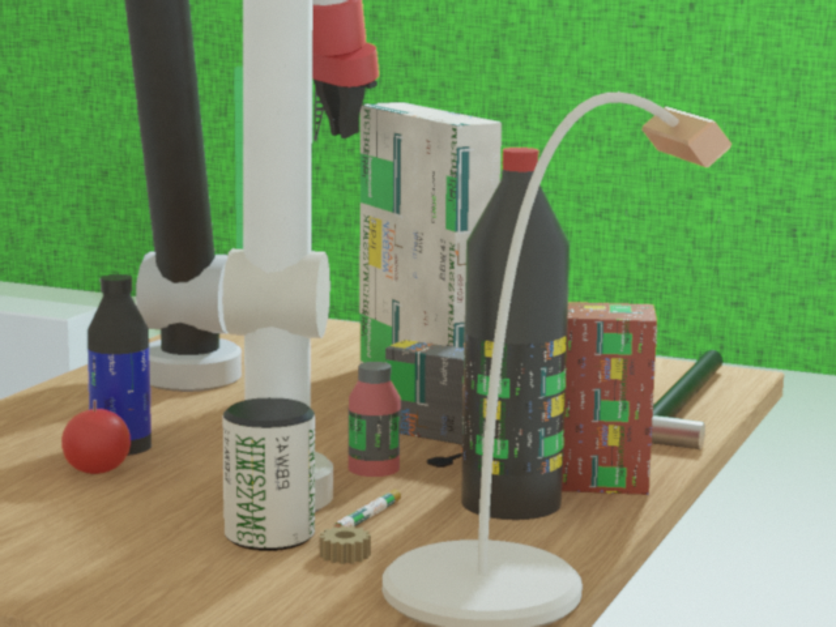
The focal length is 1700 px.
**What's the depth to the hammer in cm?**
174 cm

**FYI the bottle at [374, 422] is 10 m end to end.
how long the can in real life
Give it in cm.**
12 cm

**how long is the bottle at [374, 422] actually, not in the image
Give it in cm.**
I think there's been a mix-up: it looks like 10 cm, not 10 m.

